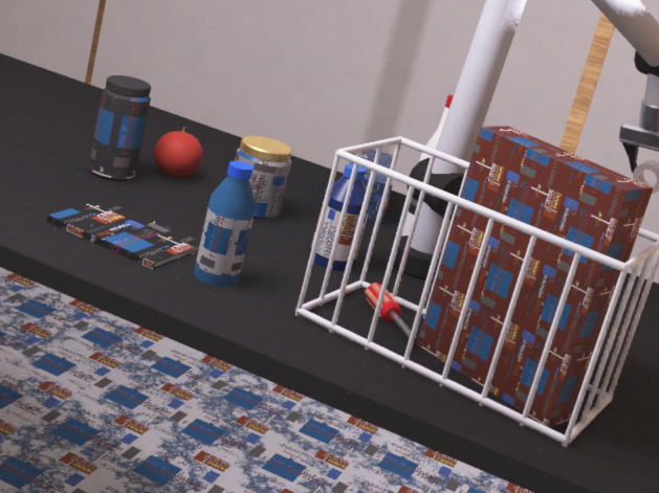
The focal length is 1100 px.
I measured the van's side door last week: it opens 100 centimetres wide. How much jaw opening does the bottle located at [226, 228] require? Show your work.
Distance: about 135.7 cm
Endpoints: (205, 218), (249, 228)
Span in pixels = sqrt((249 - 205)^2 + (228 - 218)^2) = 45 px
True span = distance * span in pixels / focal length = 135.7 * 45 / 1100 = 5.6 cm
